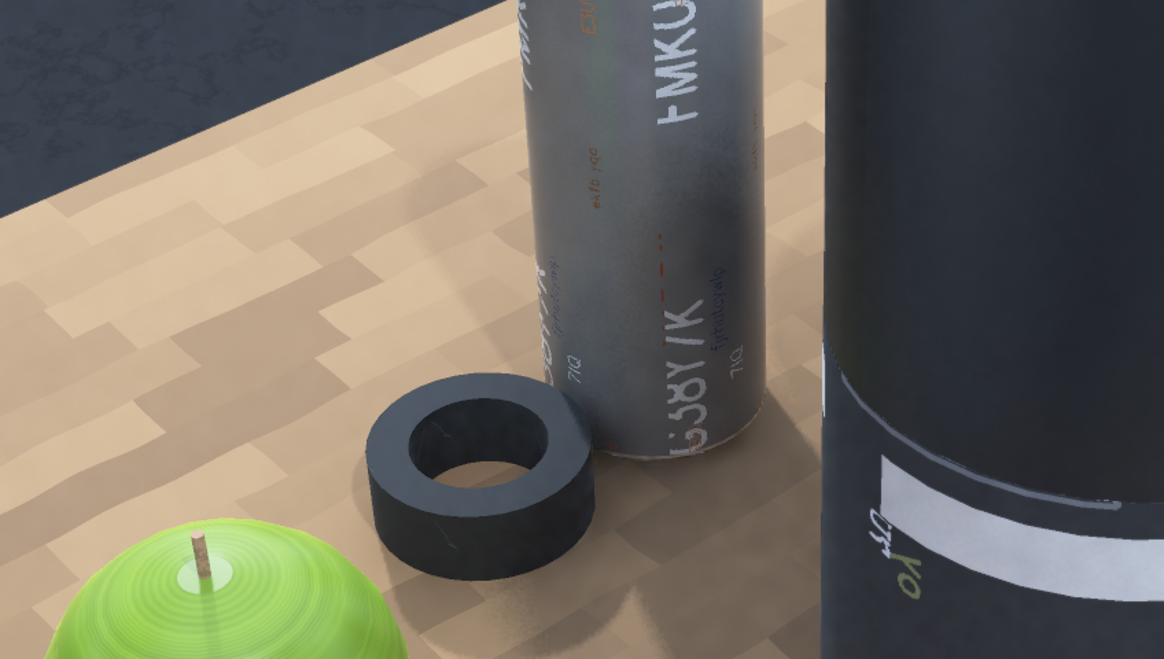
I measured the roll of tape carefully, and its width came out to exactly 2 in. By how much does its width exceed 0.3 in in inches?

That comes to 1.7 in.

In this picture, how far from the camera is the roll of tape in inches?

22.6 in from the camera.

